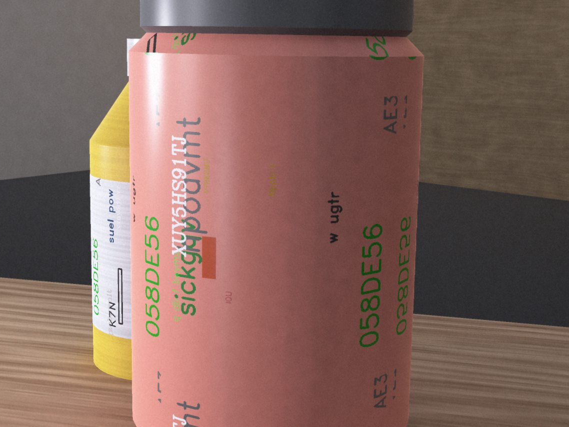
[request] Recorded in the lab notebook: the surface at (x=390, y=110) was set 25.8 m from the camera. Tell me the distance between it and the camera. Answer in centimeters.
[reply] 25.8 m can't be right. It looks like about 25.8 centimetres.
